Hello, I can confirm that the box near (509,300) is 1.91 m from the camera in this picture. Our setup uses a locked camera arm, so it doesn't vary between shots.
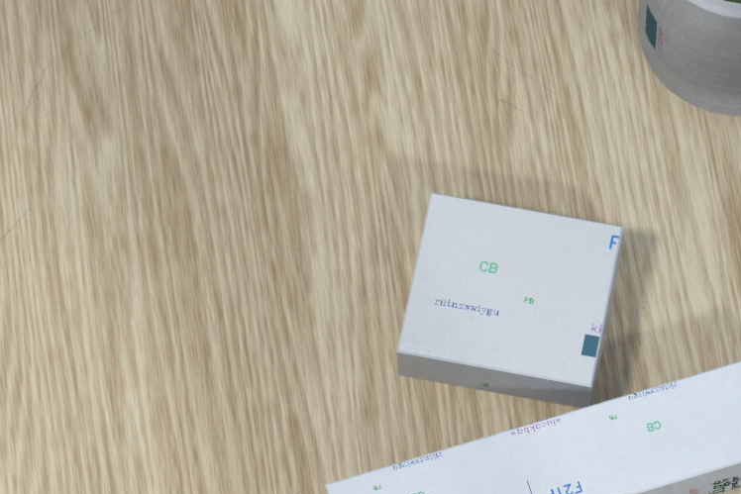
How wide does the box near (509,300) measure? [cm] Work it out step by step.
Depth = 191.0 cm (your figure)
Endpoints: (411, 282), (607, 318)
Size in the image = sqrt((607 - 411)^2 + (318 - 282)^2) = 199 px
Focal length ≈ 4650 px
True size = depth * size in the image / focal length = 191.0 * 199 / 4650 = 8.2 cm
